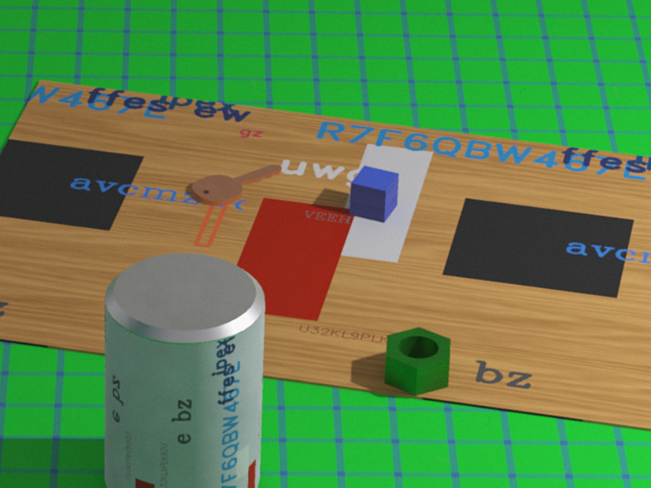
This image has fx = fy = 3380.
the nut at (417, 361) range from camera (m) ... 1.68
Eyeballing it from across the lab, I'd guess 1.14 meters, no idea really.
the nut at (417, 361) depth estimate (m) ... 1.68
